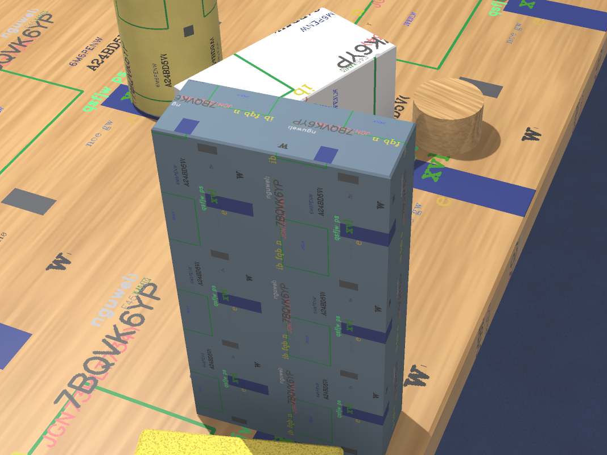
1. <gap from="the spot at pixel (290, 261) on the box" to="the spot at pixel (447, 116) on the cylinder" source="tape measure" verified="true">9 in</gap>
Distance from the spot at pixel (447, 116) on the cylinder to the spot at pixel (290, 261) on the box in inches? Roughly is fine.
9 in, going by the figure you gave.
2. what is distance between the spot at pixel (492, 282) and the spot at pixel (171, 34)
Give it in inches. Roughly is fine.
Straight line: 9 in.
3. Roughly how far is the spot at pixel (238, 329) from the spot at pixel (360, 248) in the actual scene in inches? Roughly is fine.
I get 3 in.
